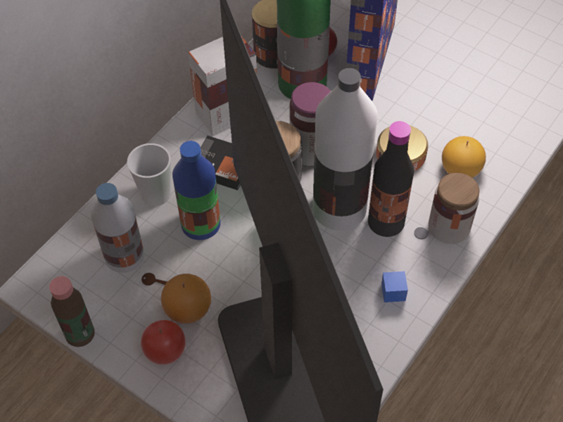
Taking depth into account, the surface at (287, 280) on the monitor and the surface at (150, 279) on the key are 386 mm apart.
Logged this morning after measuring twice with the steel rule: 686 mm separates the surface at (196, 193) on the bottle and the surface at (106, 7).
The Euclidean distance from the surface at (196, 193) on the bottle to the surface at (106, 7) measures 686 mm.
